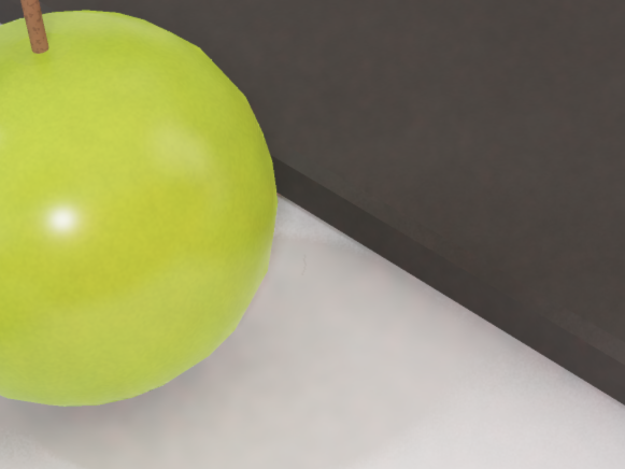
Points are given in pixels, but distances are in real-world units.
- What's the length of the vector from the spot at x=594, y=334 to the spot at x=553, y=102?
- 6.1 centimetres.
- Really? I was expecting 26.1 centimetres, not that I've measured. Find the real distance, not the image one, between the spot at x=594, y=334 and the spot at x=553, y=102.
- 6.1 centimetres.
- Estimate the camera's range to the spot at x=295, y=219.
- 32.7 centimetres.
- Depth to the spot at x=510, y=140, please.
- 31.9 centimetres.
